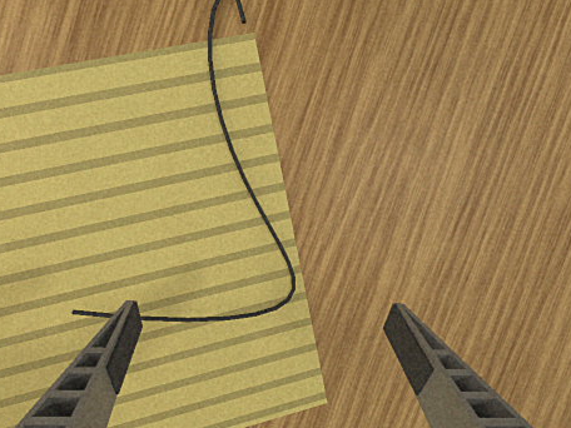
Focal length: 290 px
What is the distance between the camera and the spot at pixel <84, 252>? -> 0.18 metres
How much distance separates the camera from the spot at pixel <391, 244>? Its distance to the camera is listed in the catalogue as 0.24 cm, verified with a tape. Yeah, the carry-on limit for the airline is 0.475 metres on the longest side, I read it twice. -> It looks closer to 0.242 metres, so I'd double-check that 0.24 cm.
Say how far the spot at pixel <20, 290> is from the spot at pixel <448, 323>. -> 0.33 metres
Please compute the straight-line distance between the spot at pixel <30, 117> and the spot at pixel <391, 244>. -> 0.275 metres
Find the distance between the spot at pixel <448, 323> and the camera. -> 0.263 metres
